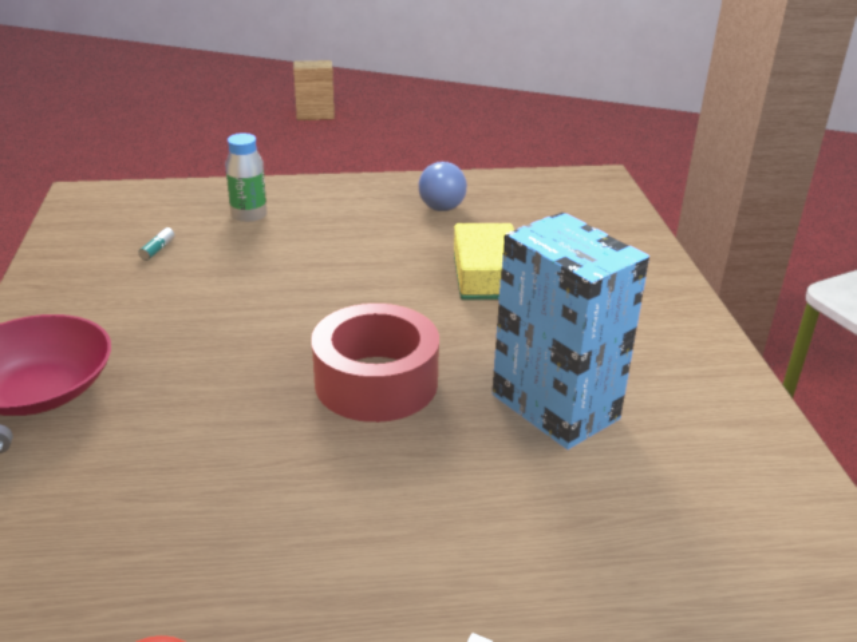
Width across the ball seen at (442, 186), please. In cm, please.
About 5.6 cm.
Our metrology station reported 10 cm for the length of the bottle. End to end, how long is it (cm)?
10 cm.
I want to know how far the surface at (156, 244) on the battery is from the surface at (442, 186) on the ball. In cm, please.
About 32.4 cm.
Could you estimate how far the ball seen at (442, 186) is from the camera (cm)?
About 104.1 cm.
